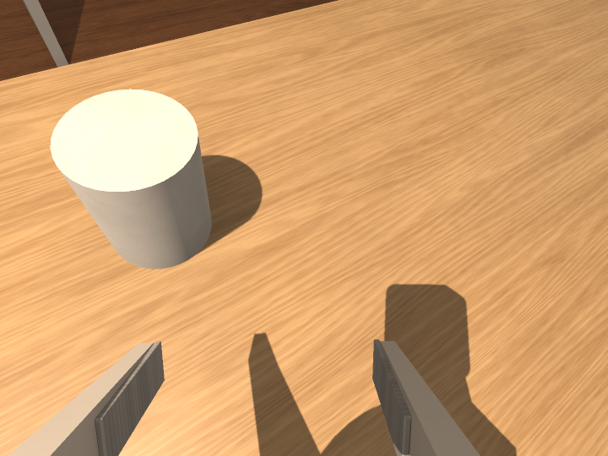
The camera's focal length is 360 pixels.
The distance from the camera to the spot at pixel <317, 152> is 25.6 centimeters.
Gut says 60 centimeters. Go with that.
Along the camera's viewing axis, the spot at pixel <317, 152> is 25.6 centimeters out.
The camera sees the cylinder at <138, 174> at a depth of 14 centimeters.
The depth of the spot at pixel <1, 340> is 17 centimeters.
